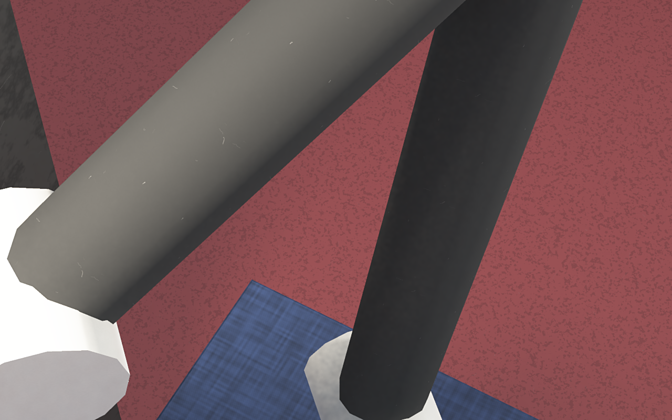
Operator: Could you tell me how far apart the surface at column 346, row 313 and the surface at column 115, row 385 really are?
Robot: 158.2 cm
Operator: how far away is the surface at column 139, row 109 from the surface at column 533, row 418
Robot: 59.2 cm
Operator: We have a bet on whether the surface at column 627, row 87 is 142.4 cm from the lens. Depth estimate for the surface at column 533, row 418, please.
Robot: 105.6 cm
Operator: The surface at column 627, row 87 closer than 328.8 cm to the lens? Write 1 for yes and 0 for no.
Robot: 1
